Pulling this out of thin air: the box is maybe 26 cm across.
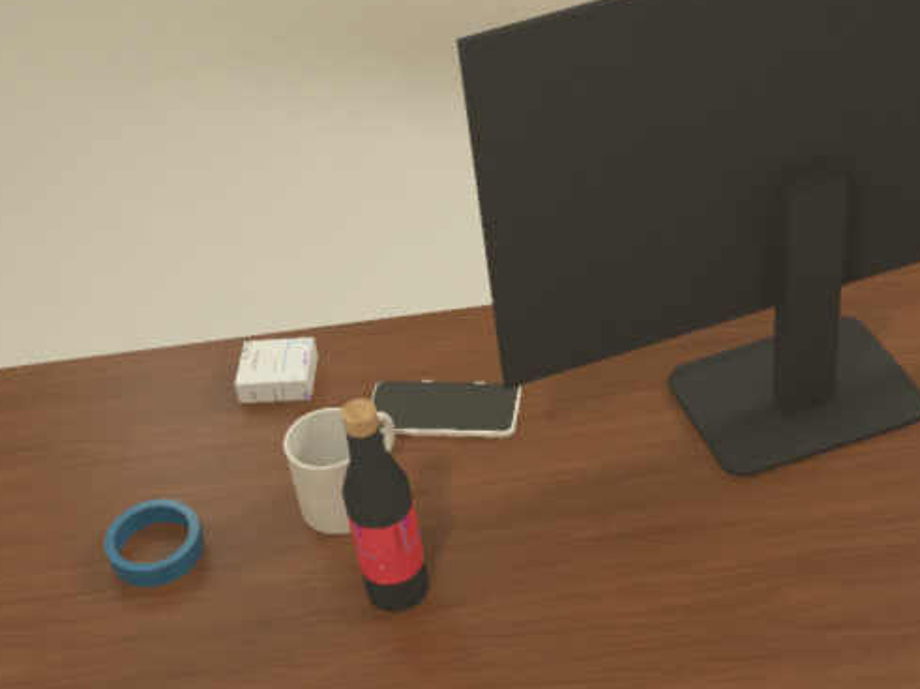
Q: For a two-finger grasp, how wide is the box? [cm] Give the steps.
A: Distance from the camera ~ 169.1 cm
Edge pixels: (238, 372), (314, 368)
Size in the image = sqrt((314 - 238)**2 + (372 - 368)**2) = 76 px
Focal length ~ 1570 px
Actual size = distance from the camera * size in the image / focal length = 169.1 * 76 / 1570 = 8.2 cm
